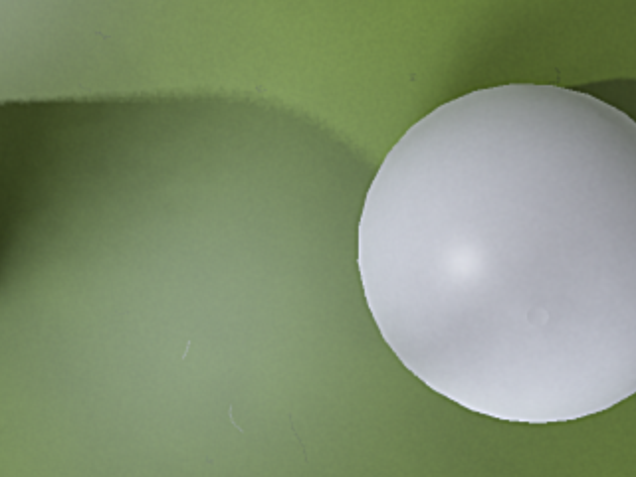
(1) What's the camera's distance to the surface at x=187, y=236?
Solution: About 180 millimeters from the camera.
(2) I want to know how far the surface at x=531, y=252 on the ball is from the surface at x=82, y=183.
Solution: About 110 millimeters, straight-line.
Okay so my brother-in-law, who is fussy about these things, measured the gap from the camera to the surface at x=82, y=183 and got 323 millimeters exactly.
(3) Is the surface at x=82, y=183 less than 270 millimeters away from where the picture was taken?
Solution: Nope.
